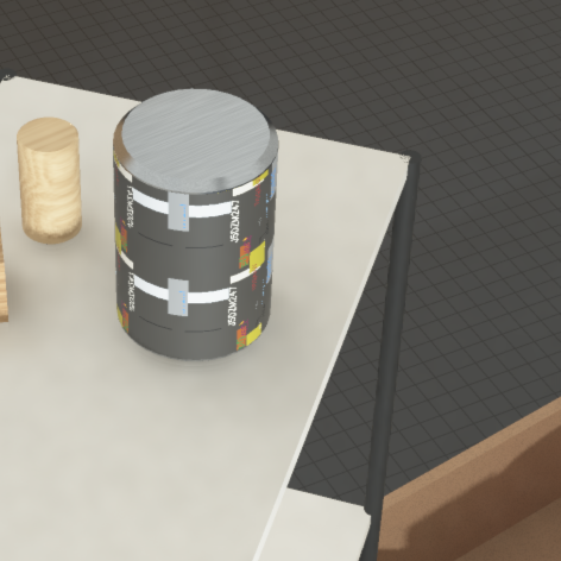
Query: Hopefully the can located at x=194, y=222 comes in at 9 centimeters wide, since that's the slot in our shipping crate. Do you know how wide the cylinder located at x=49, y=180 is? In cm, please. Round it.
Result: 3 centimeters
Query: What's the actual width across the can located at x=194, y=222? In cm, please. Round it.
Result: 7 centimeters
